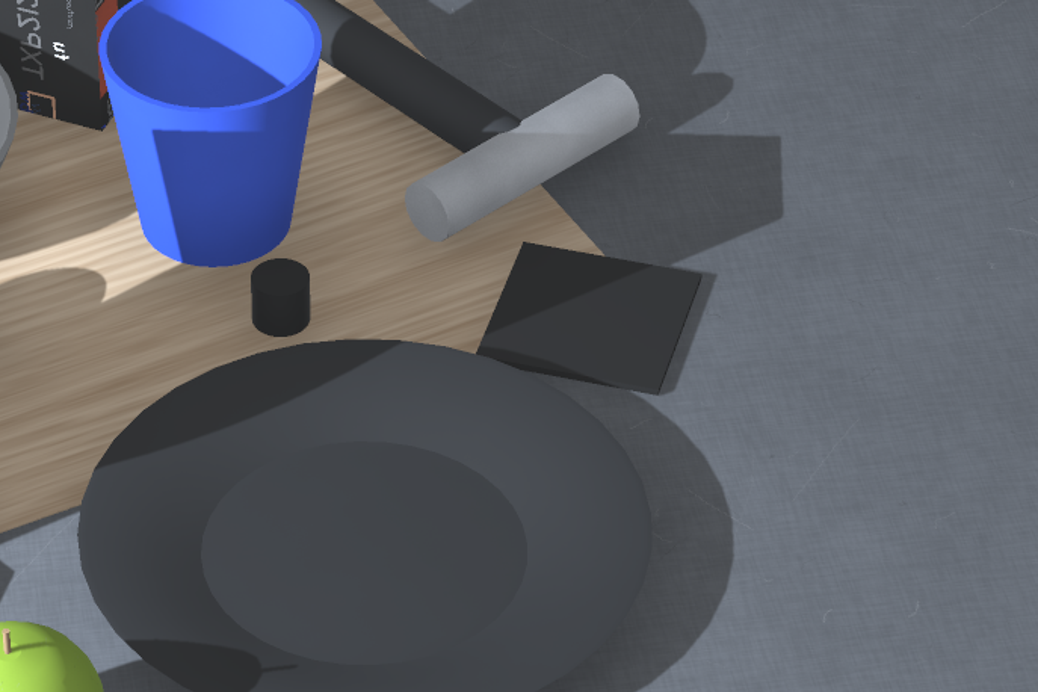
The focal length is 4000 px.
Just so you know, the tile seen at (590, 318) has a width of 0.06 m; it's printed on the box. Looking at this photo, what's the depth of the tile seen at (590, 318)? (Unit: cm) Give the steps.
Physical size = 6.0 cm (as stated)
Edge pixels: (499, 300), (681, 334)
Size in pixels = sqrt((681 - 499)^2 + (334 - 300)^2) = 185 px
Depth = focal length * physical size / size in pixels = 4000 * 6.0 / 185 = 129.7 cm
